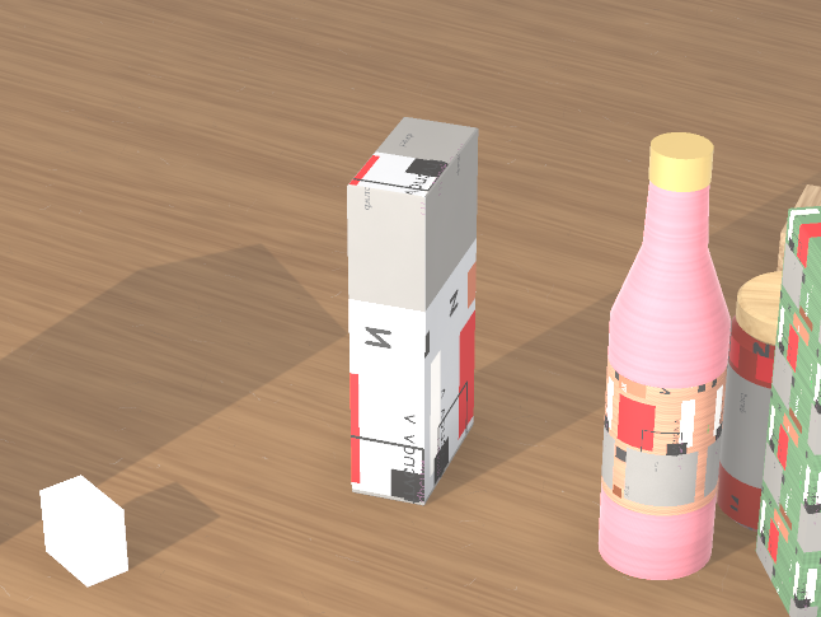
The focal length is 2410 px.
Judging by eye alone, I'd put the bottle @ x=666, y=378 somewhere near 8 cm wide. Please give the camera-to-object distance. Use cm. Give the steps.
Physical size ≈ 5.9 cm
Edges: (608, 351), (727, 360)
Size in the image = √((727 − 608)² + (360 − 351)²) = 119 px
Distance from the camera = focal length × physical size ÷ size in the image = 2410 × 5.9 ÷ 119 = 119.5 cm
